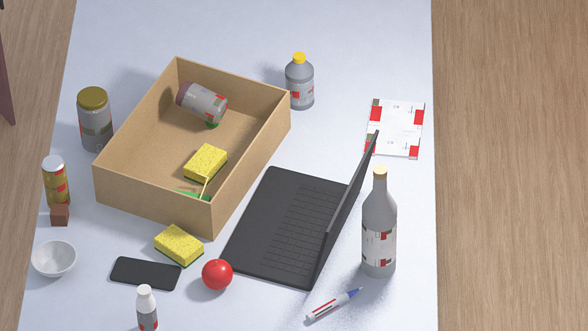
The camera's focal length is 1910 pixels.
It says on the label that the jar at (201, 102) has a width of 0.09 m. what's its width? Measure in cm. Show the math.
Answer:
Physical span = 9.0 cm (from the question)
No estimate is needed, so the answer is 9.0 cm.
